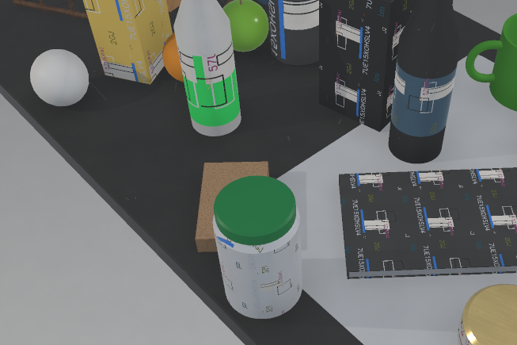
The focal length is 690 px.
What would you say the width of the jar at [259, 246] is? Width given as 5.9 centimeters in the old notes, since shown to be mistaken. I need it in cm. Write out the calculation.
Distance ~ 57.4 cm
Opposite edges: (217, 249), (300, 245)
Apparent size = sqrt((300 - 217)**2 + (249 - 245)**2) = 83 px
Actual size = distance * apparent size / focal length = 57.4 * 83 / 690 = 6.9 cm
